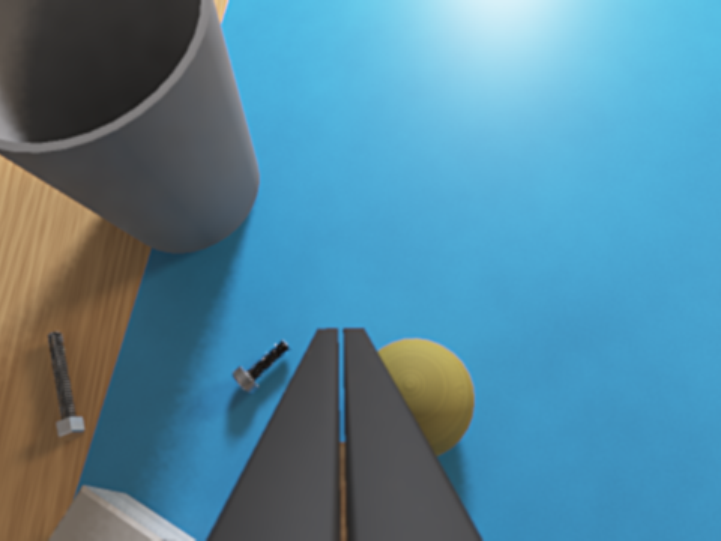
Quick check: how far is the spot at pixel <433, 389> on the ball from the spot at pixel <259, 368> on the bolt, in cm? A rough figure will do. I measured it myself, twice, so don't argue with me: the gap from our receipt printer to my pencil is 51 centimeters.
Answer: 7 centimeters
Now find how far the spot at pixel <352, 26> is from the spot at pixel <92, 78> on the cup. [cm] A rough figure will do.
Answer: 12 centimeters
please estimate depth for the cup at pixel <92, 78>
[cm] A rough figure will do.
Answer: 27 centimeters
